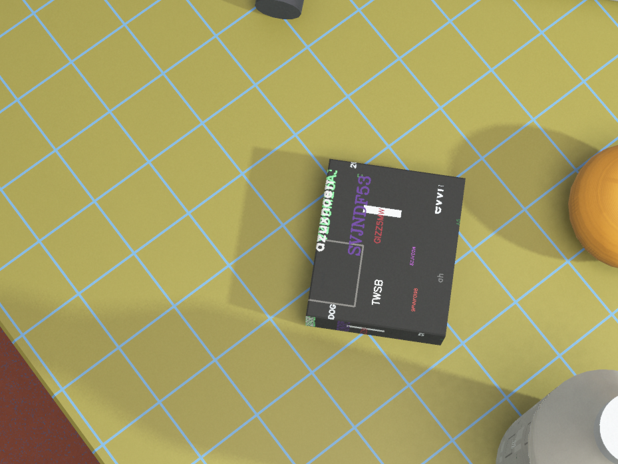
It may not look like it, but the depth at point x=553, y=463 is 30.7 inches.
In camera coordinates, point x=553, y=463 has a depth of 30.7 inches.
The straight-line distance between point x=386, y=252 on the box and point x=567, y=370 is 5.7 inches.
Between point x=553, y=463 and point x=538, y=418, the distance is 1.1 inches.
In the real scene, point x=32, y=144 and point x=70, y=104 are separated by 1.5 inches, point to point.
